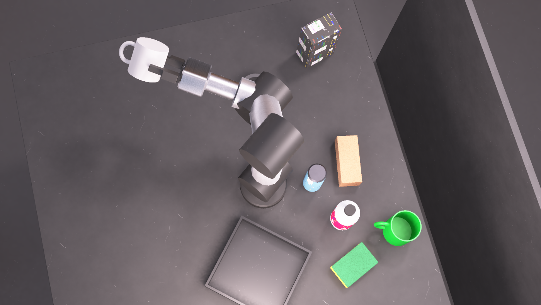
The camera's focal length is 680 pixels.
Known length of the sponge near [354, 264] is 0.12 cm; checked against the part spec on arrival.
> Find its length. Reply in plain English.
Roughly 0.12 metres. The 0.12 cm figure must have the wrong number or unit.
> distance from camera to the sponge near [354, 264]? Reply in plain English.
The camera is 1.89 metres from the sponge near [354, 264].
